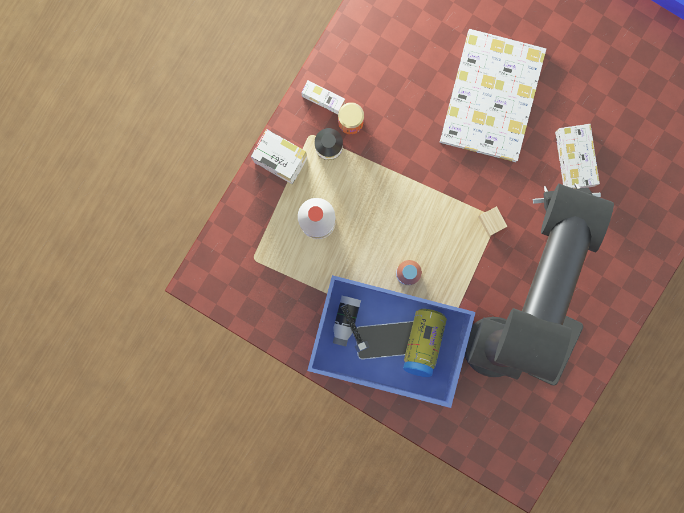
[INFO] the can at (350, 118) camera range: 3.6 m
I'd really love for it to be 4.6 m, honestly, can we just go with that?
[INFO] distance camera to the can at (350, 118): 3.6 m
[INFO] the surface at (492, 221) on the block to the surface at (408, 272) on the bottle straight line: 0.2 m
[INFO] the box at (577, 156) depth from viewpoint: 3.7 m
